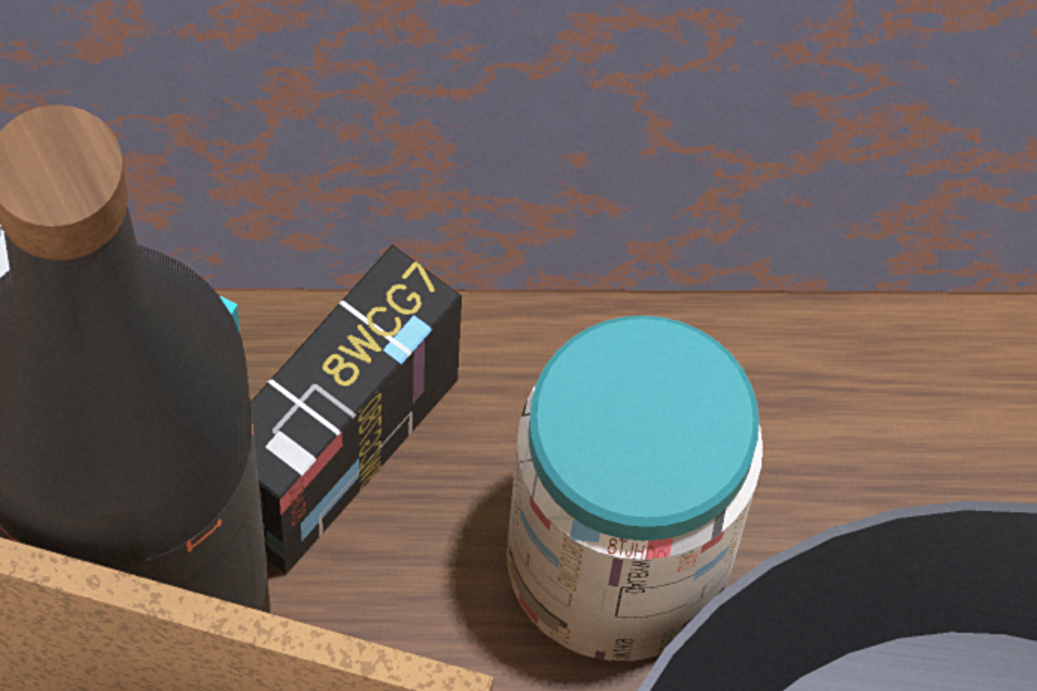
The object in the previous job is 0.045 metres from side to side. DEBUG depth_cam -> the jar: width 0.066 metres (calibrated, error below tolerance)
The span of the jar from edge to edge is 0.066 metres.
